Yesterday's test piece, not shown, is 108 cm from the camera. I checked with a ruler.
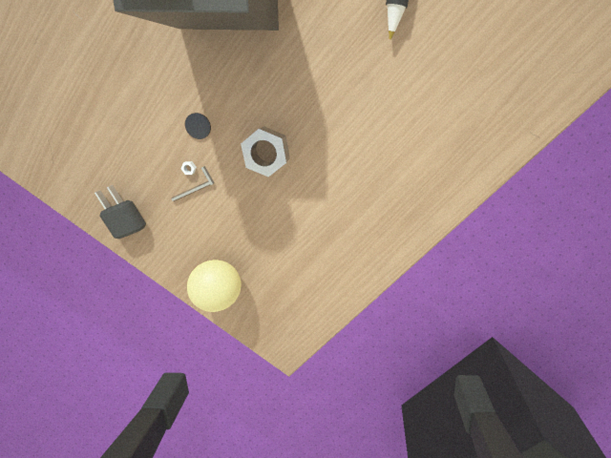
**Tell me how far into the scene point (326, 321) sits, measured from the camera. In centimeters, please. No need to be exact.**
36 cm

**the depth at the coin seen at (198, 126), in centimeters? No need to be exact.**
31 cm

